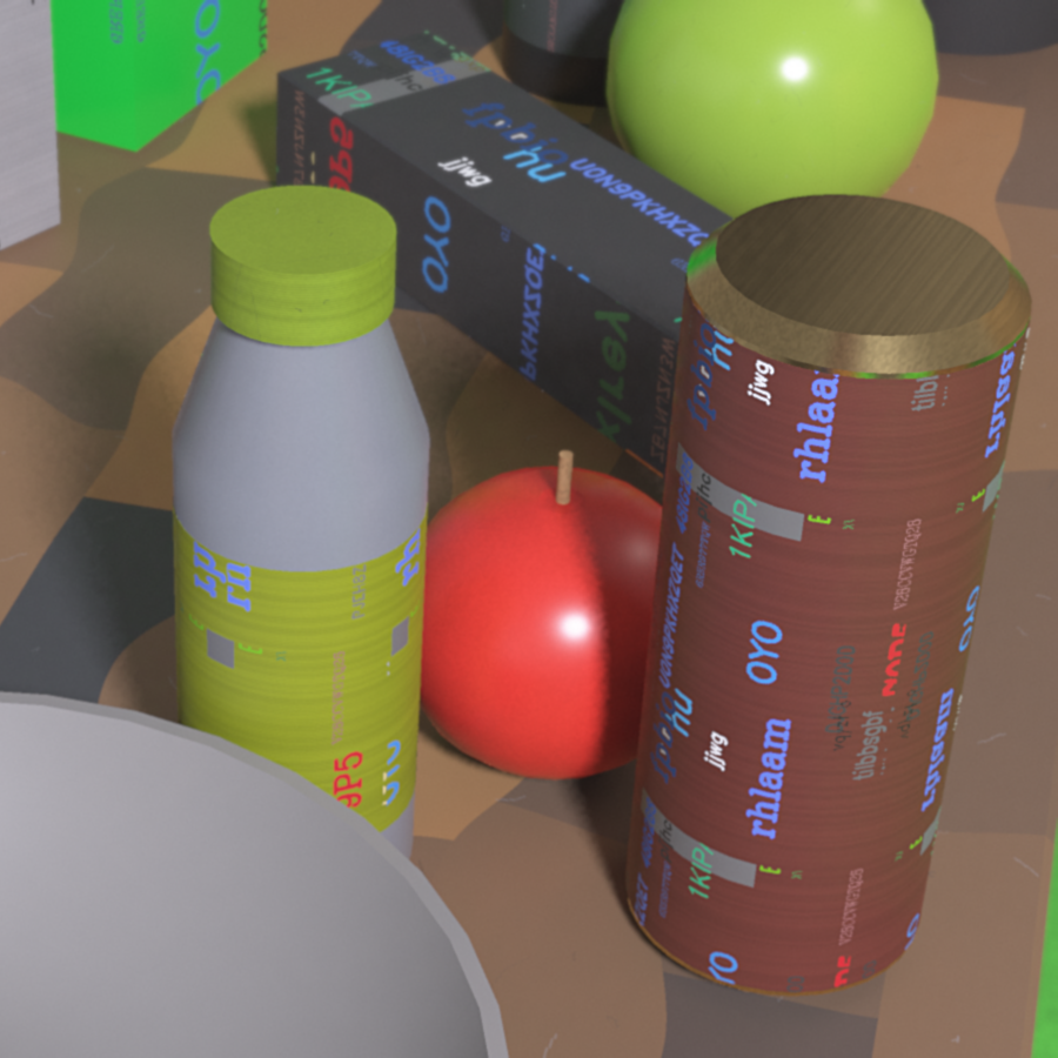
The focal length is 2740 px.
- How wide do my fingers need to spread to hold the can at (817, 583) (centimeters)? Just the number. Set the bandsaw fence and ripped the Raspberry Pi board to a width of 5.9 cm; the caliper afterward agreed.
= 5.2
